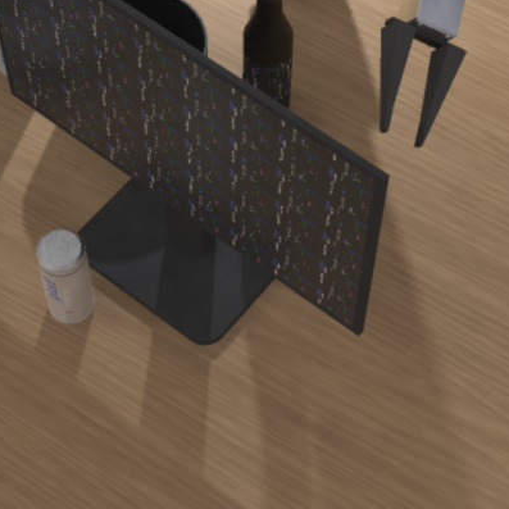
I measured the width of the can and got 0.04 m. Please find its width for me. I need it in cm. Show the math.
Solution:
Actual size = 4.0 cm (your figure)
No estimate is needed, so the answer is 4.0 cm.
